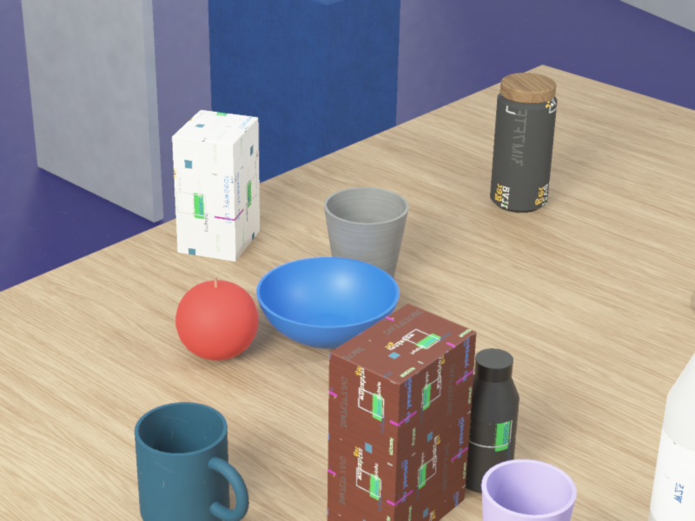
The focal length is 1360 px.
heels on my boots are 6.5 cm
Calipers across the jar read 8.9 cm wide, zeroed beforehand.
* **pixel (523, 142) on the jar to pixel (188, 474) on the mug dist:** 89.1 cm.
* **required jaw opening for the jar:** 8.9 cm.
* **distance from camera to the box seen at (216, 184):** 192.3 cm.
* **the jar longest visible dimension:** 21.6 cm.
